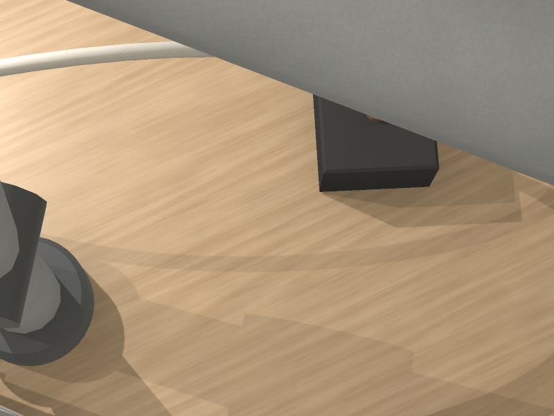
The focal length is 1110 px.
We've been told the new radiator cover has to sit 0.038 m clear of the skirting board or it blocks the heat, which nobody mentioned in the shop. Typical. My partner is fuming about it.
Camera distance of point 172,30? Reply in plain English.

Measured from the camera, point 172,30 is 0.209 m away.

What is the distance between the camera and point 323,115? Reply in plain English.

Relative to the camera, point 323,115 sits at a depth of 0.741 m.

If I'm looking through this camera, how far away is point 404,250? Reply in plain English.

Relative to the camera, point 404,250 sits at a depth of 0.768 m.

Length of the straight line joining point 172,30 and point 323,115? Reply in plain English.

The segment joining point 172,30 and point 323,115 has a length of 0.536 m.

